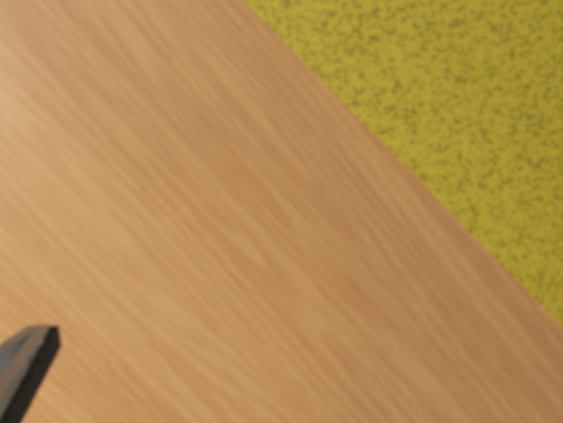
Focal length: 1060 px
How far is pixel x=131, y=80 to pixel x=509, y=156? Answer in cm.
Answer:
14.1 centimeters.
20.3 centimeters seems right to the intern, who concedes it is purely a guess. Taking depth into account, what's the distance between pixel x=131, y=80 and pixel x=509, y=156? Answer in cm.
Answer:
14.1 centimeters.
